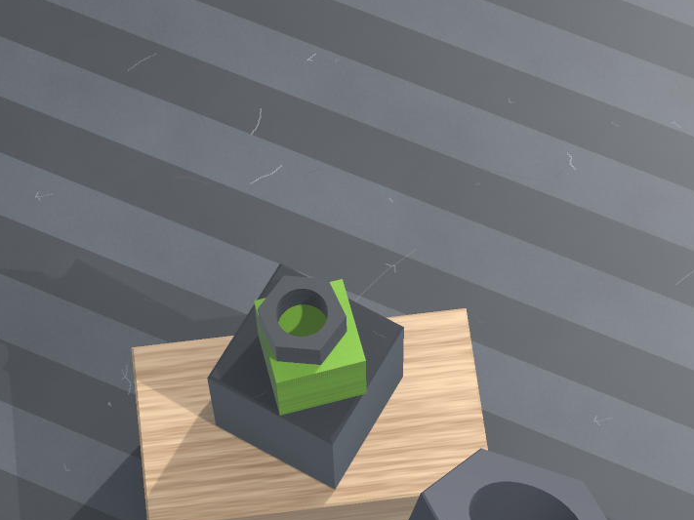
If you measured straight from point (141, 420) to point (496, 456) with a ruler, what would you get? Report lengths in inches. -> 10.7 inches
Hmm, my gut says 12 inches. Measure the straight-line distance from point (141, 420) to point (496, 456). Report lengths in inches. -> 10.7 inches
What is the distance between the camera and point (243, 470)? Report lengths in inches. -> 25.9 inches
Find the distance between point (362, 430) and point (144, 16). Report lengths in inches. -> 8 inches
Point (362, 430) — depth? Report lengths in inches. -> 25.6 inches
